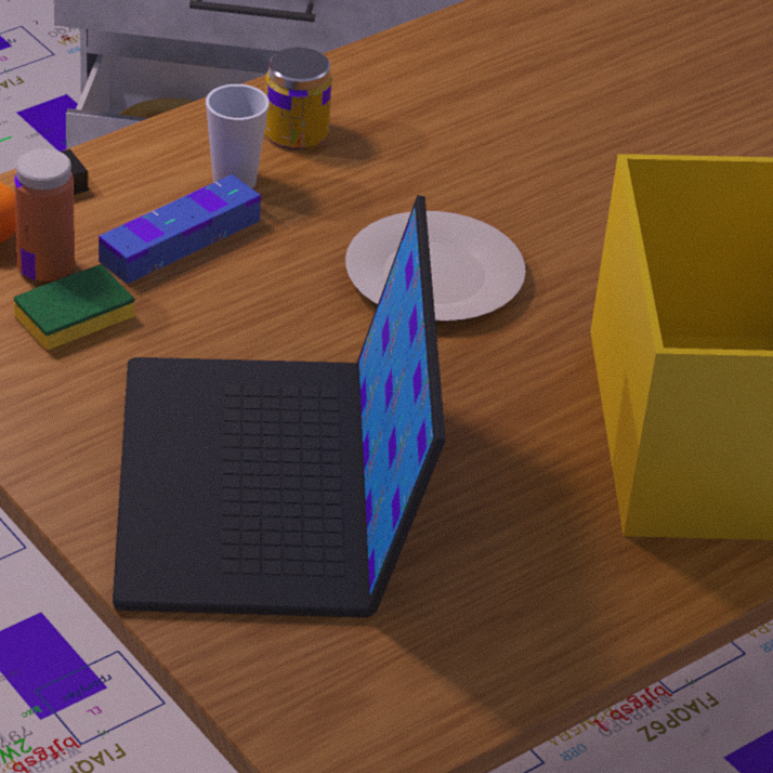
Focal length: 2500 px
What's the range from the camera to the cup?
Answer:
It's 8.8 ft away.
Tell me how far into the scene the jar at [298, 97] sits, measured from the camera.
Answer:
That's 9 ft.
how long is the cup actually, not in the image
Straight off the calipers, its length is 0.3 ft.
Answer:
The answer is 0.3 ft.
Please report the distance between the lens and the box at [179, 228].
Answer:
That's 7.9 ft.
